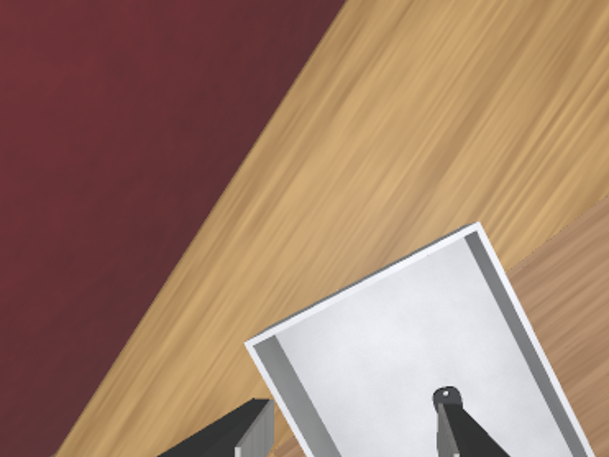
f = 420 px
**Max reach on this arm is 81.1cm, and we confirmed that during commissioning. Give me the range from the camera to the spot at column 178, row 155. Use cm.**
Roughly 87.9cm.

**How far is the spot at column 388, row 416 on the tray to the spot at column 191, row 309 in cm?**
Roughly 14.5cm.

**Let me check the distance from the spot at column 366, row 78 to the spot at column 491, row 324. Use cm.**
Roughly 17.2cm.

